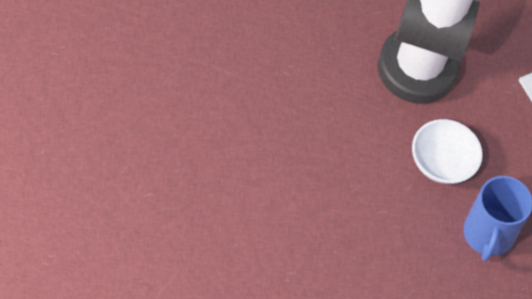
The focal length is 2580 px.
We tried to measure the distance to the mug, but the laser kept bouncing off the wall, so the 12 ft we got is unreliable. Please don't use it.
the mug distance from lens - 14 ft
